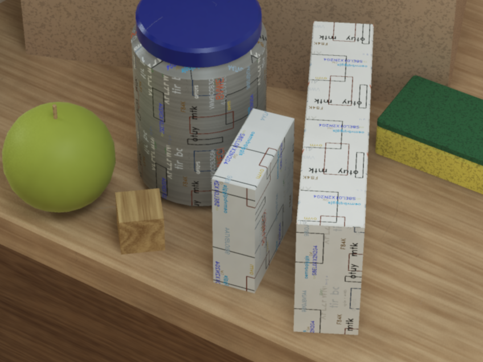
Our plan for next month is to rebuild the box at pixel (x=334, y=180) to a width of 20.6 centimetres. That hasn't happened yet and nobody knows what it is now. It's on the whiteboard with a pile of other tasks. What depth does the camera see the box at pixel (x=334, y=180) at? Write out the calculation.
True size ≈ 3.8 cm
Opposite edges: (300, 176), (366, 179)
Size in pixels = √((366 − 300)² + (179 − 176)²) = 66 px
Focal length ≈ 1830 px
Distance from the camera = focal length × true size ÷ size in pixels = 1830 × 3.8 ÷ 66 = 105.4 cm
